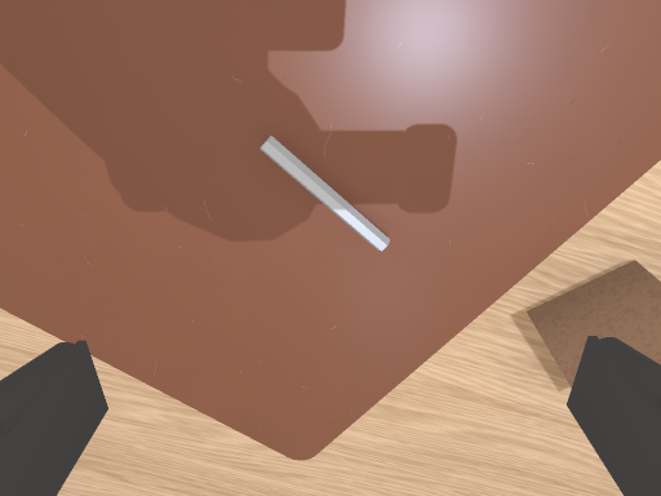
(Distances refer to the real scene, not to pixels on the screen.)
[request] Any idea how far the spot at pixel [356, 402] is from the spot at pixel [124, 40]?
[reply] roughly 227 millimetres
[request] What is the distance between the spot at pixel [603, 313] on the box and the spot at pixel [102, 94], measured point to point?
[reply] roughly 247 millimetres
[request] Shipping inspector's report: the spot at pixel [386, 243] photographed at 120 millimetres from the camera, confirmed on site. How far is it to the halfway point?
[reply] 60 millimetres
